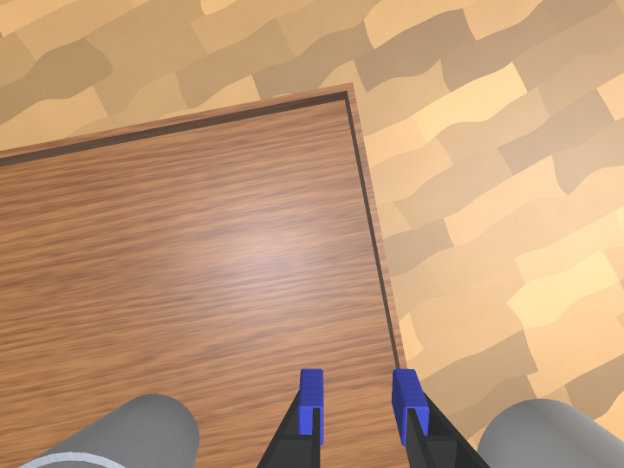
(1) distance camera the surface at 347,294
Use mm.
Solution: 244 millimetres
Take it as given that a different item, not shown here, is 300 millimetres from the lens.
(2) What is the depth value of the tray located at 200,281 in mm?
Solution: 244 millimetres
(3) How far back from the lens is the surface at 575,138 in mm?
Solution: 246 millimetres
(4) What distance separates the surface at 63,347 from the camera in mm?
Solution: 245 millimetres
